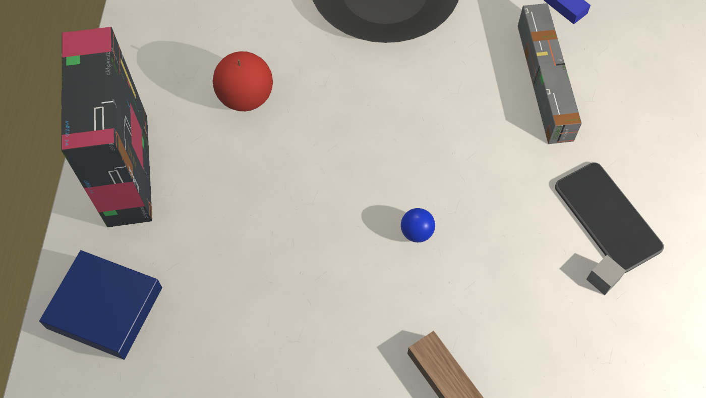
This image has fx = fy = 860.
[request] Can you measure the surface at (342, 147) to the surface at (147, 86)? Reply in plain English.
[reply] approx 28.7cm
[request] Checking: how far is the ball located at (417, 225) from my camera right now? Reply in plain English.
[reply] Roughly 104.7cm from the viewpoint.
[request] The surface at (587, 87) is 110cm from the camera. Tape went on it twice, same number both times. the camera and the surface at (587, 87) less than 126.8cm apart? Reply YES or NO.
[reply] YES
